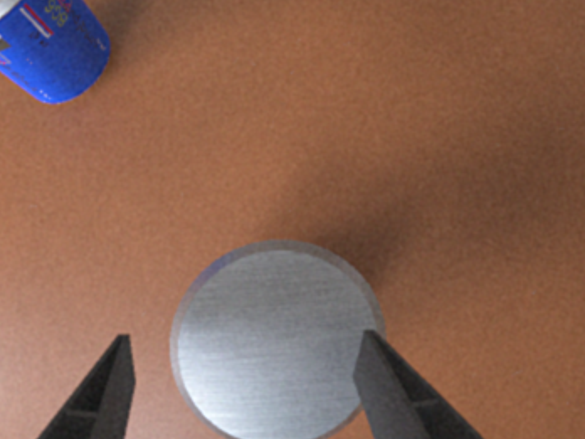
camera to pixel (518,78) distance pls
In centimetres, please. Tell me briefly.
Close to 26.6 cm.
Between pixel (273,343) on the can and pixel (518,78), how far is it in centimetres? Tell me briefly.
About 26.8 cm, straight-line.
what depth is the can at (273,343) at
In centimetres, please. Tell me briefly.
Roughly 12.7 cm.
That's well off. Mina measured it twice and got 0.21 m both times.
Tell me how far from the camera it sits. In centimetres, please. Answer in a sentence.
That's 21 cm.
